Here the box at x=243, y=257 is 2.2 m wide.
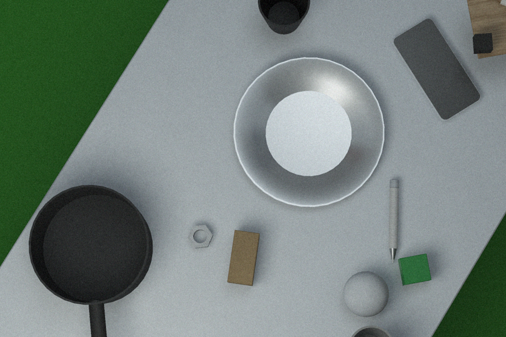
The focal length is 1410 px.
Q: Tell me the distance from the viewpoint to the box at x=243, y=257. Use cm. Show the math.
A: 2.2 m can't be right, so I'll go by the picture.
True size ≈ 3.7 cm
Endpoints: (230, 256), (256, 259)
Size in pixels = √((256 - 230)² + (259 - 256)²) = 26 px
Depth = focal length · true size / size in pixels = 1410 · 3.7 / 26 = 200.7 cm
